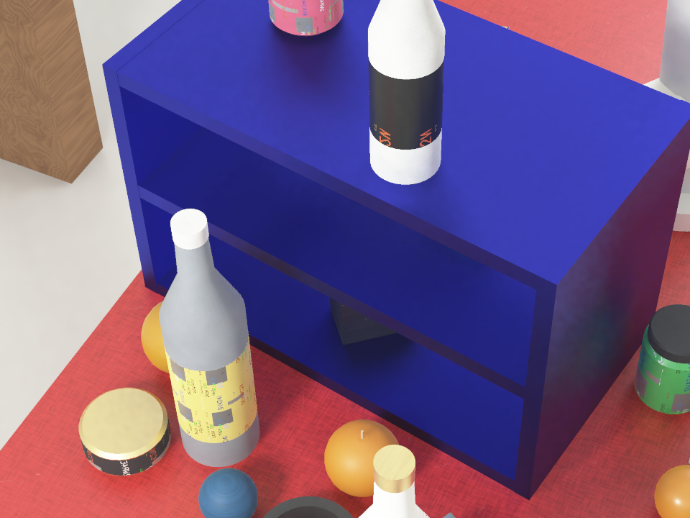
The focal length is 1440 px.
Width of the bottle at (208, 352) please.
0.07 metres.

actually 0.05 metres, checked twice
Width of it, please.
0.05 metres.

